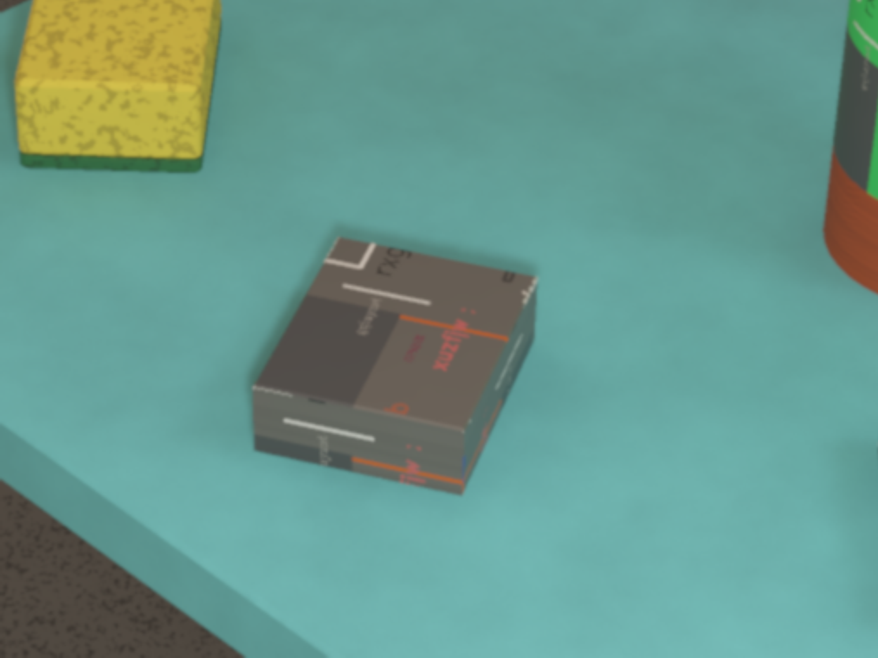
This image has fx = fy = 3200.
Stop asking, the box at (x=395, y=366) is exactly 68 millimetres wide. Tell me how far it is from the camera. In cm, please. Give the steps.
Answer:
True size ≈ 6.8 cm (given)
Edge pixels: (281, 339), (511, 389)
Size in the image = sqrt((511 - 281)^2 + (389 - 339)^2) = 235 px
Depth = focal length * true size / size in the image = 3200 * 6.8 / 235 = 92.6 cm
